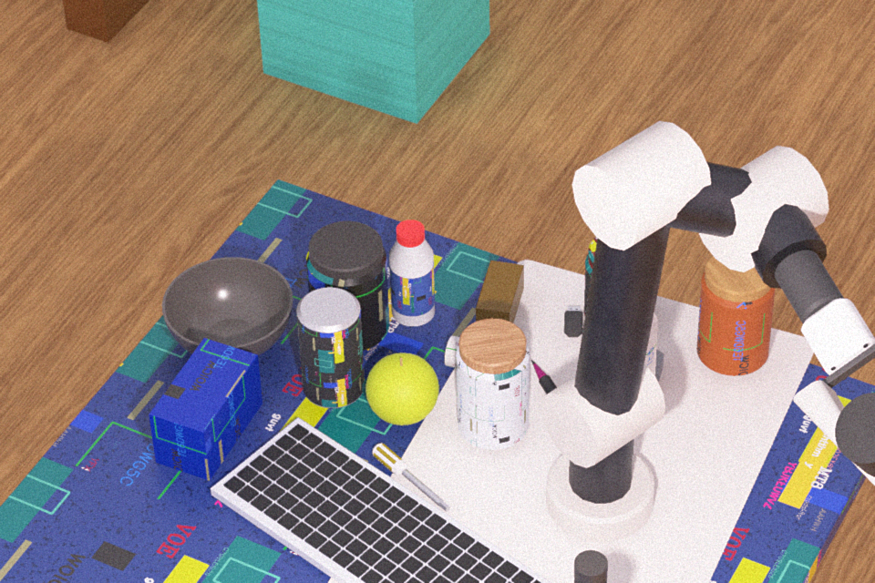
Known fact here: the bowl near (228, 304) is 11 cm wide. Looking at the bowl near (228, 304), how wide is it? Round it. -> No need to estimate: it's 11 cm.
